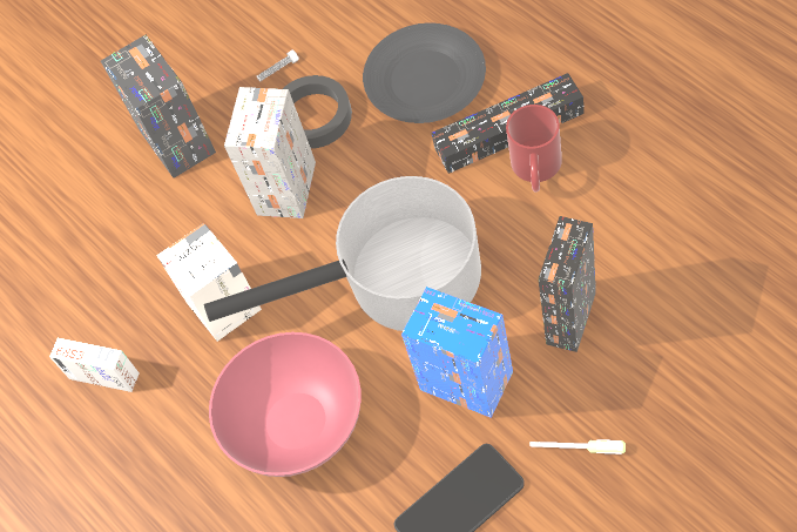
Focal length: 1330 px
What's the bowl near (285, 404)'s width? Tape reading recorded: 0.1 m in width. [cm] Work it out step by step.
Real size = 10.0 cm (given)
No estimate is needed, so the answer is 10.0 cm.
